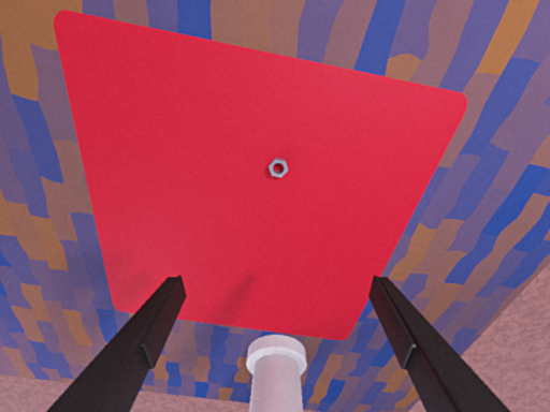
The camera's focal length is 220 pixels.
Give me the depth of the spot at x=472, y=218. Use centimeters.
23.9 cm.

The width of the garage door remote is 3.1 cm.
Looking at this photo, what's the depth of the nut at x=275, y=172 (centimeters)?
21.5 cm.

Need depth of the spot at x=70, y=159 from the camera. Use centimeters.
21.9 cm.

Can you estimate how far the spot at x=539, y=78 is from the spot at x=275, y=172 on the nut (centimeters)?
22.7 cm.

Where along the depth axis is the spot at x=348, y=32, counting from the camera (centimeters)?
17 cm.

